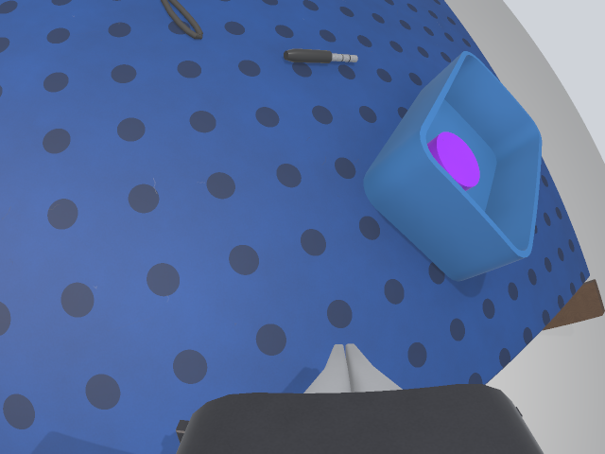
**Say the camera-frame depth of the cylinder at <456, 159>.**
0.257 m

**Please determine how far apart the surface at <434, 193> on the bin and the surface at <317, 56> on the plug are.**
0.14 m

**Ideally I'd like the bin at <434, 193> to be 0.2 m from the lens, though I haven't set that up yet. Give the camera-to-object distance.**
0.205 m

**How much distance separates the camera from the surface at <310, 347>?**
0.187 m

